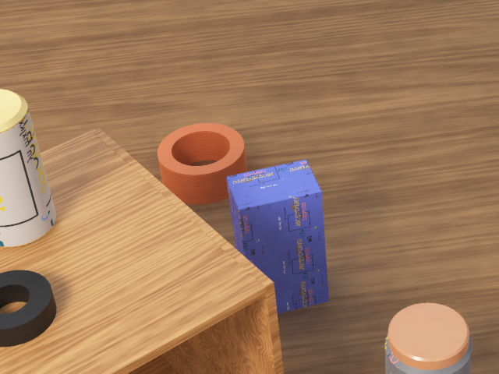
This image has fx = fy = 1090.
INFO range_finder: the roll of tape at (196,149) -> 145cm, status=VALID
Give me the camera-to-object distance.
145cm.
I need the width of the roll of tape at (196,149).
10.9cm.
